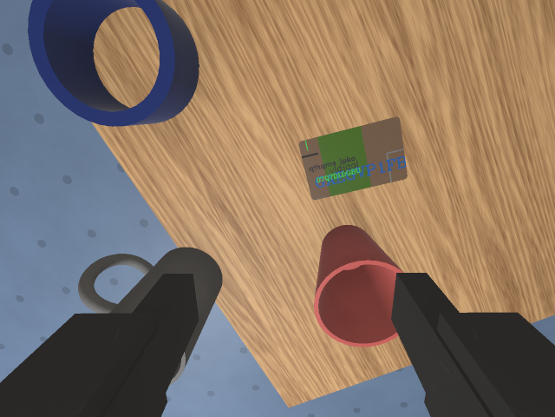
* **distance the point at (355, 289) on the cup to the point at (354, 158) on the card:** 115 millimeters.
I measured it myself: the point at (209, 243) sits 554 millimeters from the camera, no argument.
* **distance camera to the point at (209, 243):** 554 millimeters.
